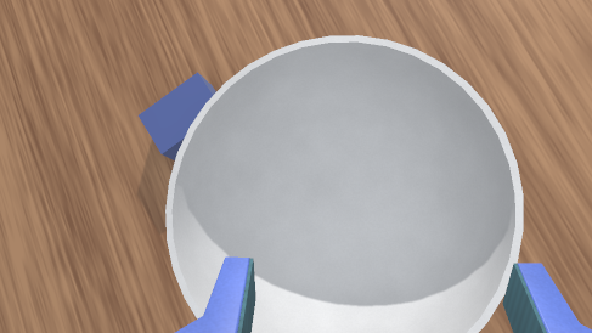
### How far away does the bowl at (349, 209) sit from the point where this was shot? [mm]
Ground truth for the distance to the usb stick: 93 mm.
274 mm from the camera.

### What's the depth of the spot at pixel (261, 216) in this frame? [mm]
It's roughly 276 mm from the lens.

